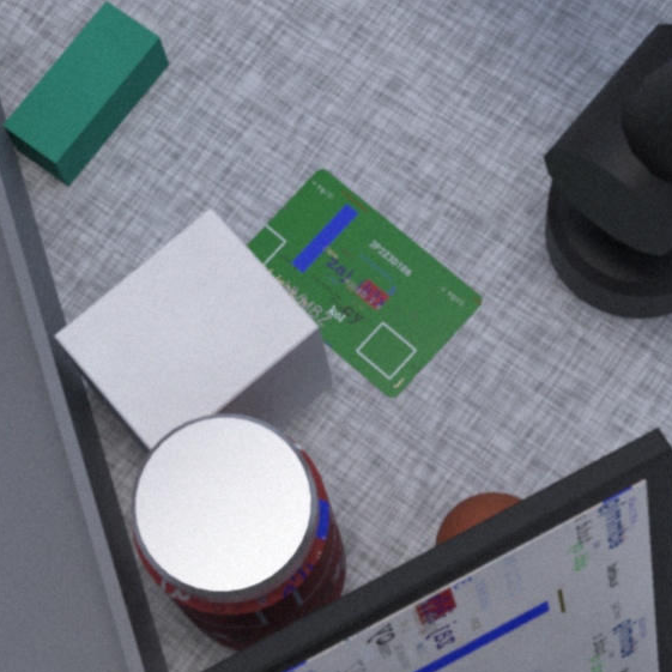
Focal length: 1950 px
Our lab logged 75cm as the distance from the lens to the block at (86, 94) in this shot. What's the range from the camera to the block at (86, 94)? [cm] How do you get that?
Depth ≈ 75.0 cm, as given
No estimate is needed, so the answer is 75.0 cm.
